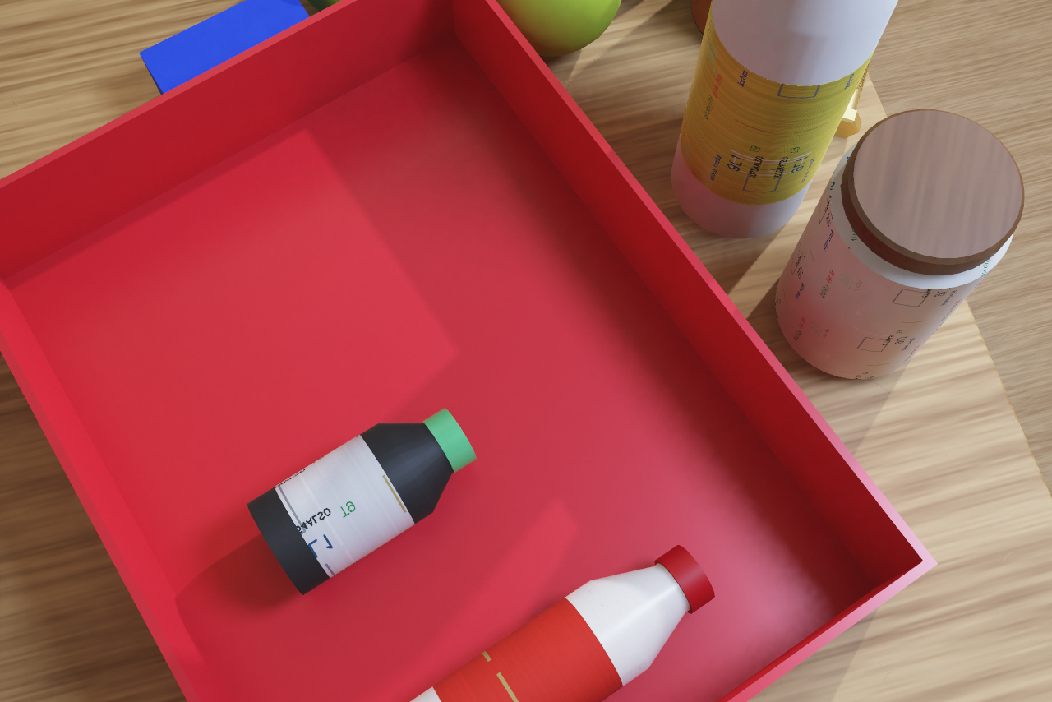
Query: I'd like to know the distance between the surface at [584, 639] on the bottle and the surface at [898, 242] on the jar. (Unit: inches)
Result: 8.6 inches
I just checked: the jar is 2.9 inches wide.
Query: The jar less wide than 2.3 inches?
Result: nope
